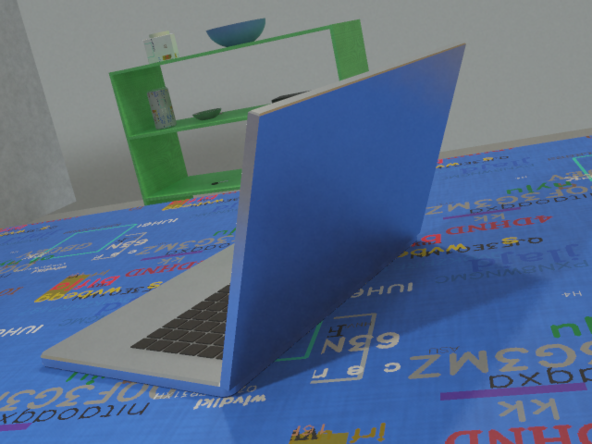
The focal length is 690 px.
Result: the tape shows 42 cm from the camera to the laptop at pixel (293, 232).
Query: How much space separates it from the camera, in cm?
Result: 42
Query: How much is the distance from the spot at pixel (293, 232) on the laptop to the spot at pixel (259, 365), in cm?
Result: 9
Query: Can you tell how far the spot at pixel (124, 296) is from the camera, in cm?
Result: 67
